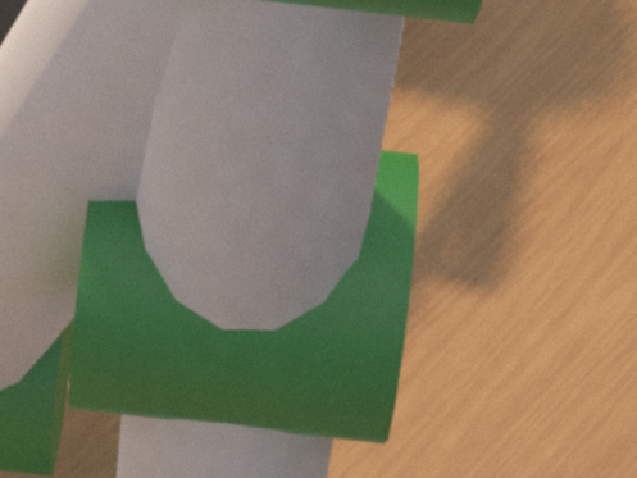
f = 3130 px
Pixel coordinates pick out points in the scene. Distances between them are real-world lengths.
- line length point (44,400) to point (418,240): 0.218 metres
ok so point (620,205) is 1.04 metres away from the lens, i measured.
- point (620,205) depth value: 1.04 metres
